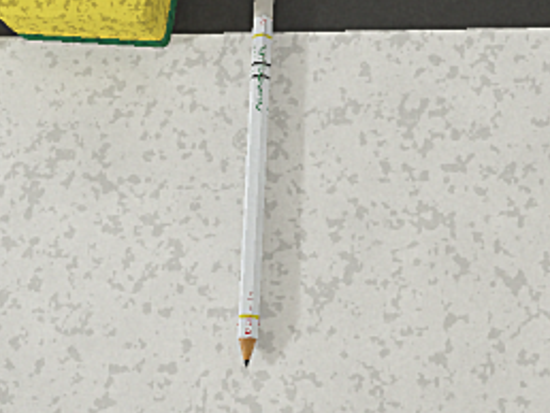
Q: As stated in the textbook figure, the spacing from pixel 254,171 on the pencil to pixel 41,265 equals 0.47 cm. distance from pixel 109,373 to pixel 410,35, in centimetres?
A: 16.7 cm
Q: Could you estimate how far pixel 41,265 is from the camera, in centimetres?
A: 39.9 cm
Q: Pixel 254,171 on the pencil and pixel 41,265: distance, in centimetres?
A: That 0.47 cm doesn't fit this picture. I'd estimate 8.9 cm.
